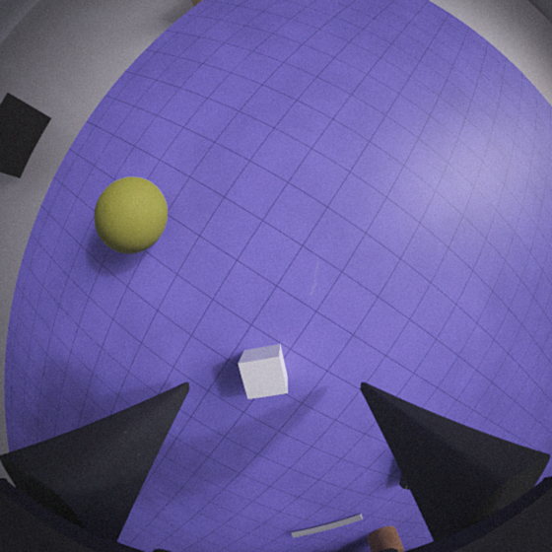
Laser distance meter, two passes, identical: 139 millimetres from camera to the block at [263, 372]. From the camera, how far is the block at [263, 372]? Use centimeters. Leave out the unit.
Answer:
13.9
